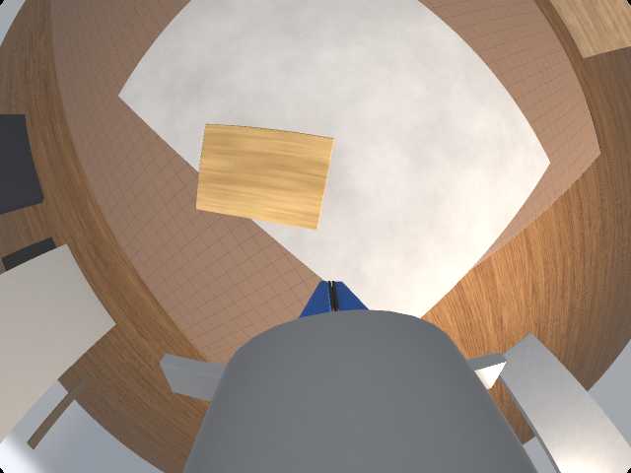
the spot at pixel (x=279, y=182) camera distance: 14.7 cm
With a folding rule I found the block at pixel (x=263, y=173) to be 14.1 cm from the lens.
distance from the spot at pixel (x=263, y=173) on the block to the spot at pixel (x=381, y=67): 12.7 cm
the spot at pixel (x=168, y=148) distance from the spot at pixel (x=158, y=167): 2 cm
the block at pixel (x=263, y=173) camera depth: 14.1 cm
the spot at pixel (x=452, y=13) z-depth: 13.2 cm
